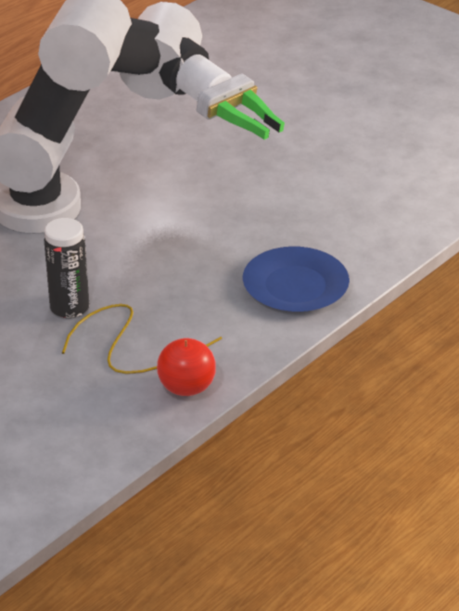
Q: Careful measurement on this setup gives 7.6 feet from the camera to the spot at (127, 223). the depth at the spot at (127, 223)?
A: 7.6 feet.
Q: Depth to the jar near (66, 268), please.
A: 6.8 feet.
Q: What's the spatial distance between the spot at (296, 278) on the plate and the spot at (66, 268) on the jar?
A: 1.1 feet.
